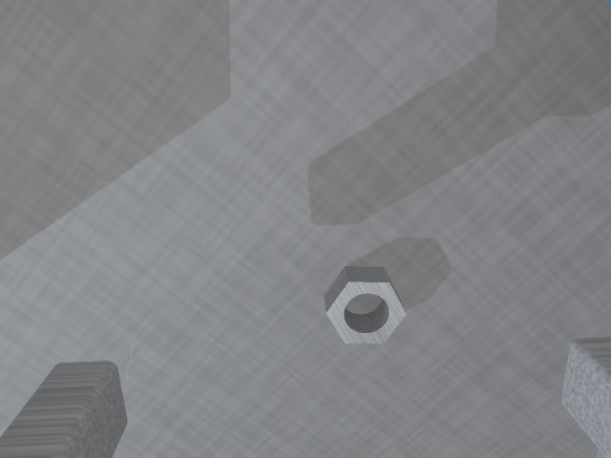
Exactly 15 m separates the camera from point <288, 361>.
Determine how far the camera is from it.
That 15 m doesn't fit this picture. I'd estimate 15 centimetres.

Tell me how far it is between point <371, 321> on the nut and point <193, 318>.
That's roughly 5.3 centimetres.

